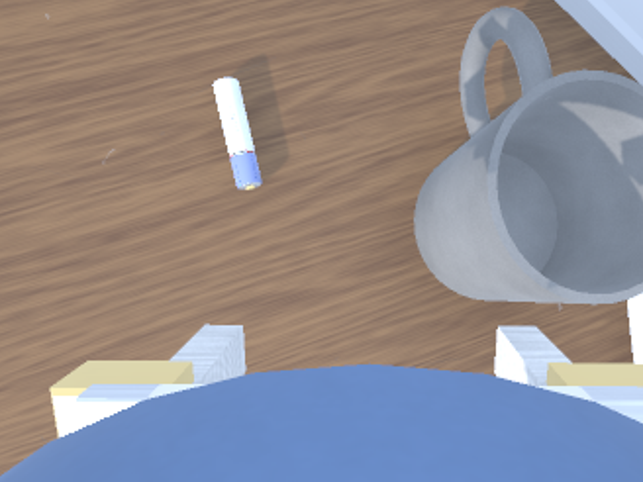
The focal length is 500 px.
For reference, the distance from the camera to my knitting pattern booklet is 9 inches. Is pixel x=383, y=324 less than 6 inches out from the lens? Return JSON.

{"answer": false}

